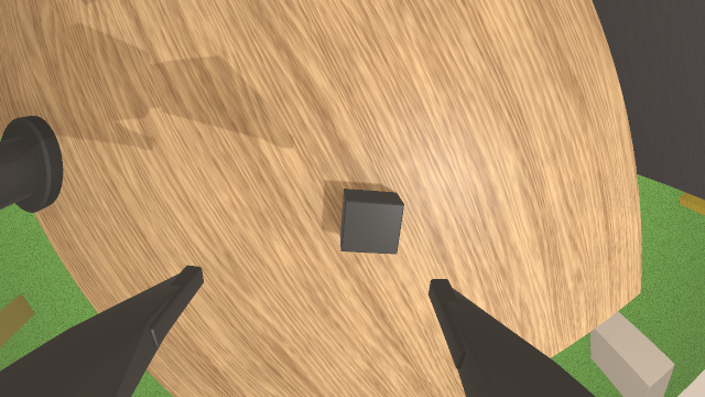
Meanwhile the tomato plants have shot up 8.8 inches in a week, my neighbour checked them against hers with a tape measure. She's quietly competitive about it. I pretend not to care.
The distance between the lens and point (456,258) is 10.3 inches.
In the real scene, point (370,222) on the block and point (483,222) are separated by 3.9 inches, point to point.
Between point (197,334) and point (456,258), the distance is 9.6 inches.
